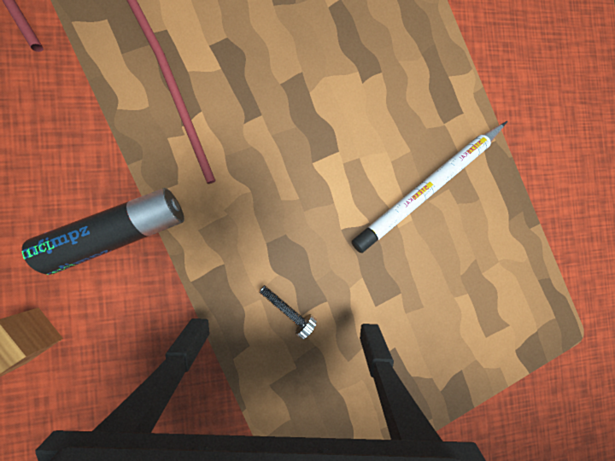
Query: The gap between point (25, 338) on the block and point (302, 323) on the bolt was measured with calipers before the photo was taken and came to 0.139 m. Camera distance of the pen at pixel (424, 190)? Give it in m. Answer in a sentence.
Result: Along the camera's viewing axis, the pen at pixel (424, 190) is 0.159 m out.
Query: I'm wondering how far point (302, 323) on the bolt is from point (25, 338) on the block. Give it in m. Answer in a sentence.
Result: The 3D distance between point (25, 338) on the block and point (302, 323) on the bolt comes to 0.139 m.
